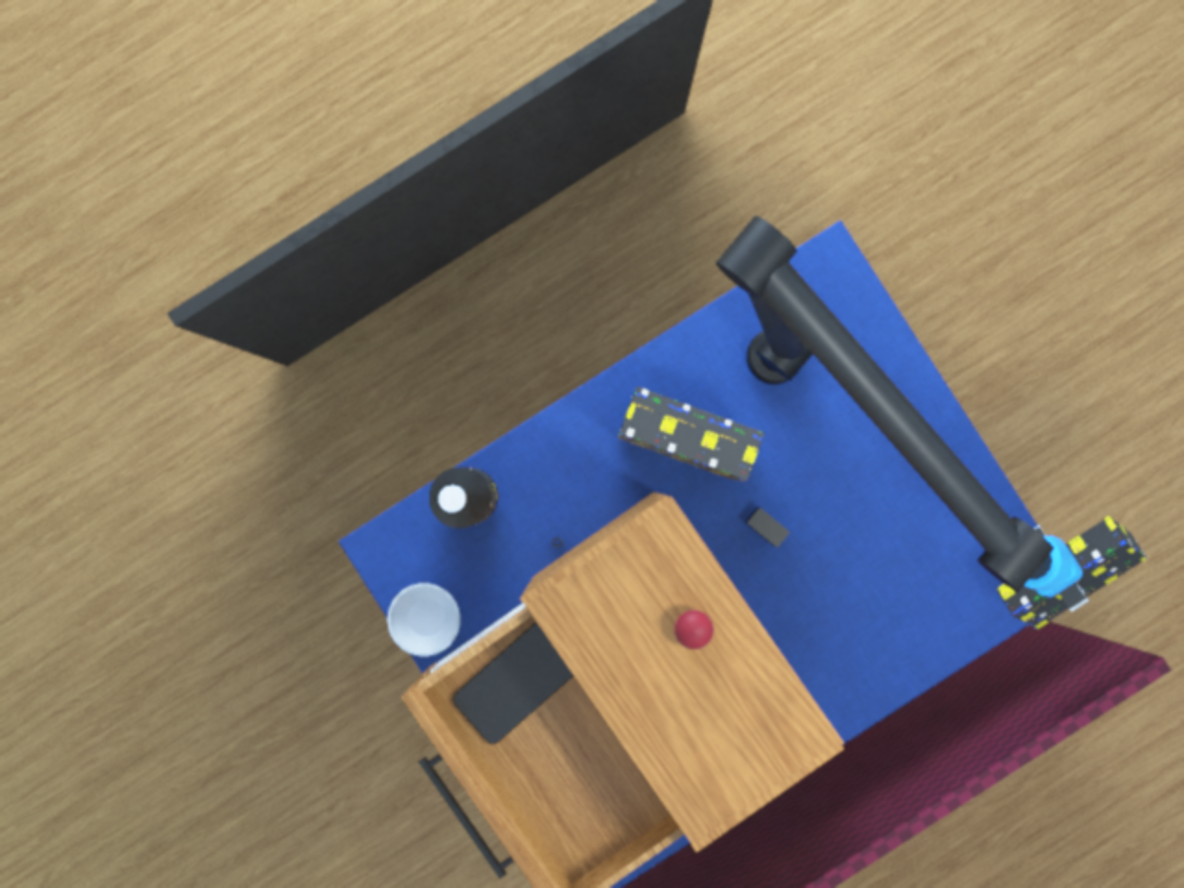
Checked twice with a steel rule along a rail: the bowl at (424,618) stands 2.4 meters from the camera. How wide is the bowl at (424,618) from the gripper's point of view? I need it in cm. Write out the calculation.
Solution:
Distance ≈ 240.0 cm, as given
Edge pixels: (389, 618), (459, 618)
Size in pixels = 459 - 389 = 70 px
Focal length ≈ 1730 px
Actual size = distance · size in pixels / focal length = 240.0 · 70 / 1730 = 9.7 cm
